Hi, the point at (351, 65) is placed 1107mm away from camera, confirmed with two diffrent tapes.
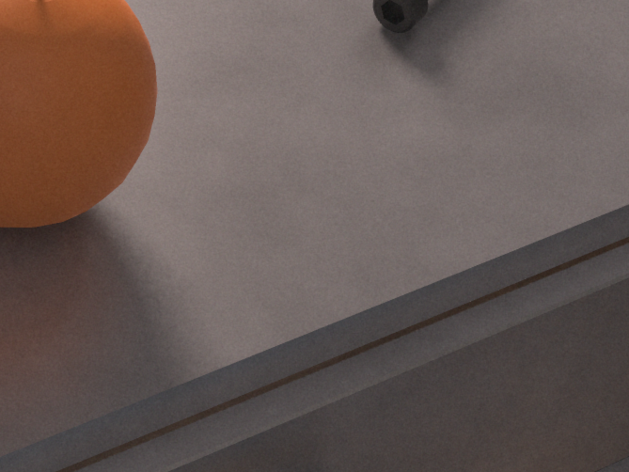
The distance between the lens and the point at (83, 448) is 961mm.
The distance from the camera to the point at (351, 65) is 1107mm.
